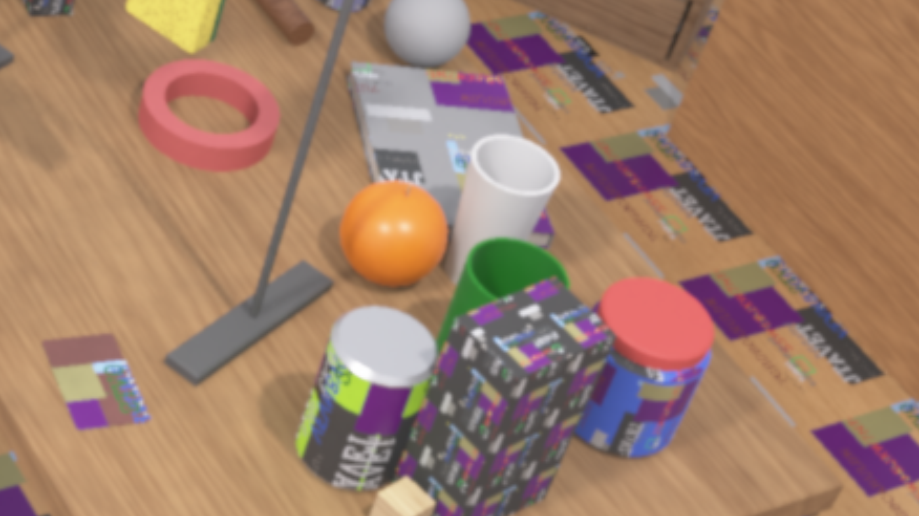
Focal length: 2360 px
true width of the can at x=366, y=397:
0.07 meters.
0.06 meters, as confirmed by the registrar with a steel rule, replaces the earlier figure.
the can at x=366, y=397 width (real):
0.06 meters.
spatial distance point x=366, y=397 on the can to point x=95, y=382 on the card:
0.17 meters.
